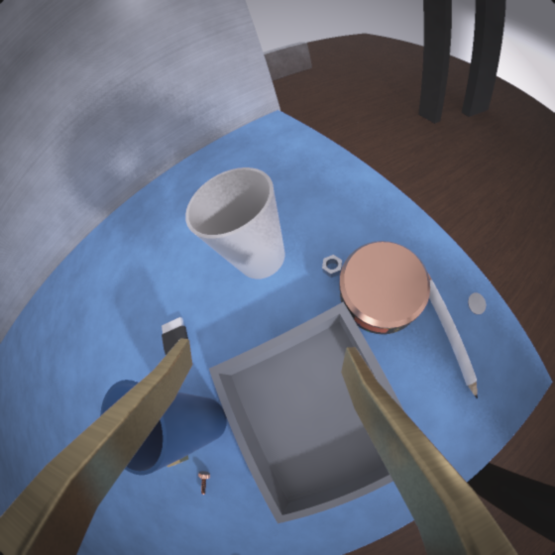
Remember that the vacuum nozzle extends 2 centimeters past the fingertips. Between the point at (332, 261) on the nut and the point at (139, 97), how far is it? 42.9 centimeters
